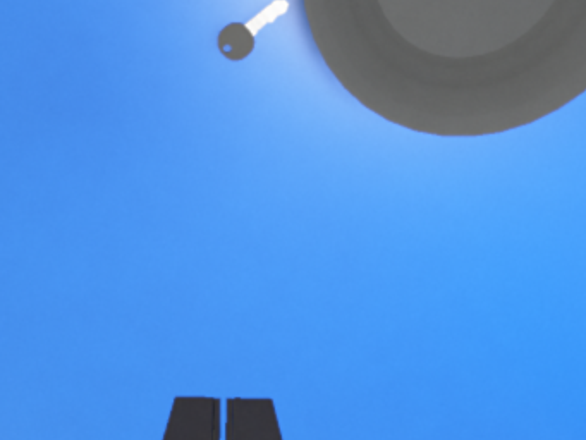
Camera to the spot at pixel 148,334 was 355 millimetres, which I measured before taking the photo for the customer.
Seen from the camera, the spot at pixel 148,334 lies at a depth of 355 millimetres.
